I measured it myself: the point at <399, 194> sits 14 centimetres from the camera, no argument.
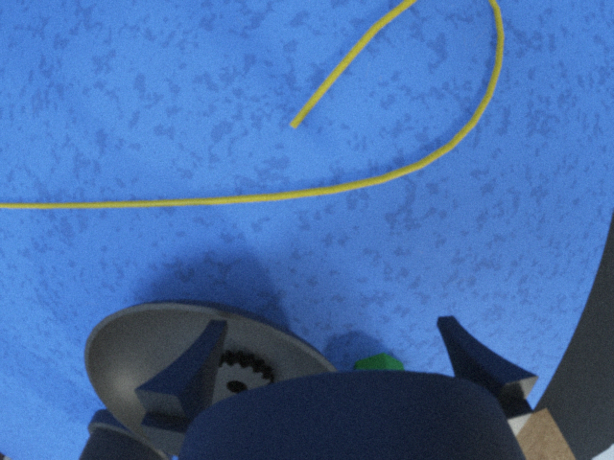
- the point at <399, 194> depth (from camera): 14 centimetres
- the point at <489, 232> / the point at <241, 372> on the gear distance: 15 centimetres
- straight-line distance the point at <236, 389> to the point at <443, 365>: 13 centimetres
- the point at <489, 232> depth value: 15 centimetres
